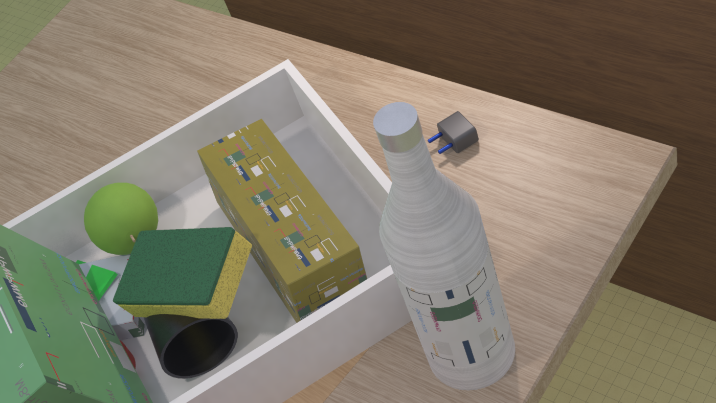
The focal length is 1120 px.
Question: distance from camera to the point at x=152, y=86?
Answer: about 50.8 in

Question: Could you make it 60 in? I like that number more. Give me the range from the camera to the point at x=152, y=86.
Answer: about 50.8 in

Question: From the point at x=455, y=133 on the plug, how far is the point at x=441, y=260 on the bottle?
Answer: about 12.6 in

